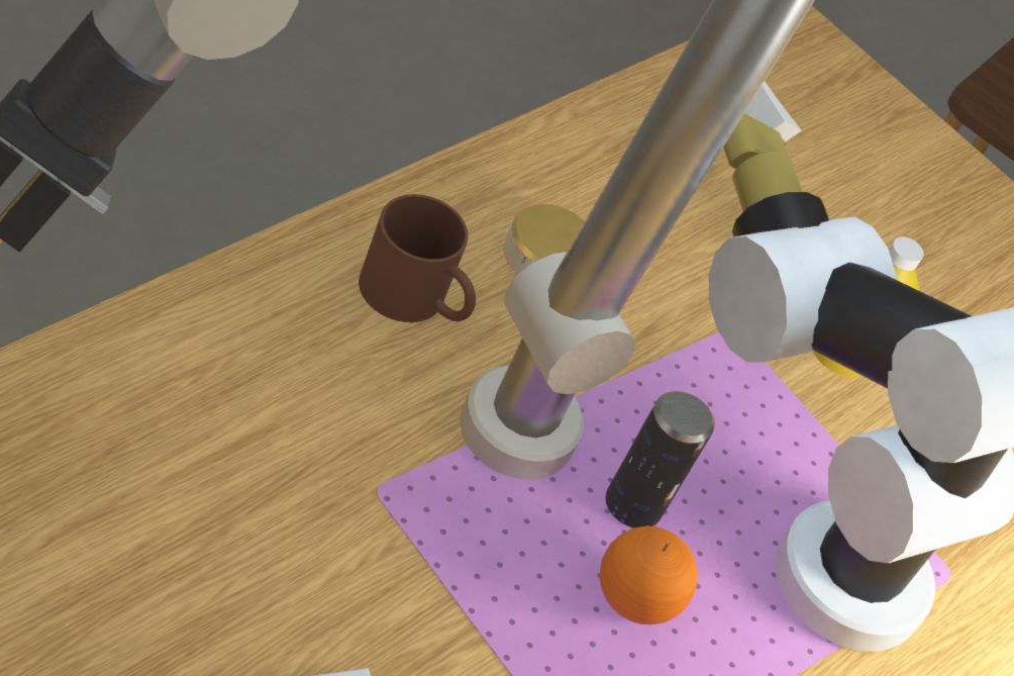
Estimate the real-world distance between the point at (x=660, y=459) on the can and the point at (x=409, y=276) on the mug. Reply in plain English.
Around 0.28 m.
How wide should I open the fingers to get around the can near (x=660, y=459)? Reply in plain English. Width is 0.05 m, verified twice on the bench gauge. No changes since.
0.05 m
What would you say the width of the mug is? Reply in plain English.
0.09 m
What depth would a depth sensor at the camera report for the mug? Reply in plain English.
1.64 m from the camera.
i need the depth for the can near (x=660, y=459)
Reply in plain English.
It's 1.54 m away.
